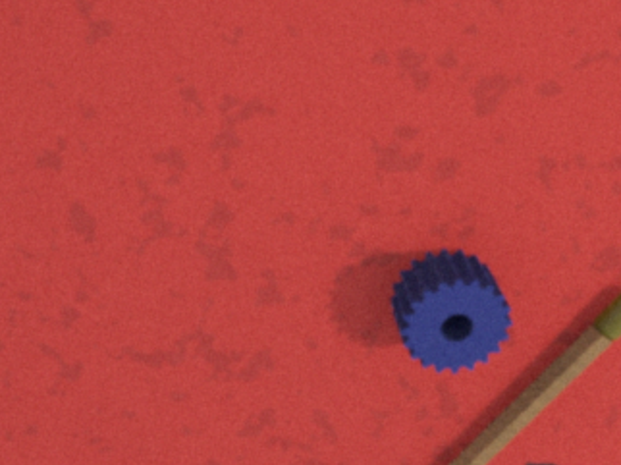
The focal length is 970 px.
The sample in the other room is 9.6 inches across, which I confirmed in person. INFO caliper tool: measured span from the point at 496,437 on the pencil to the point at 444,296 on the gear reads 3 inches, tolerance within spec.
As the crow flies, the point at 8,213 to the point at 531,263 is 7 inches.
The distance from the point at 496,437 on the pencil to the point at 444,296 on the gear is 3 inches.
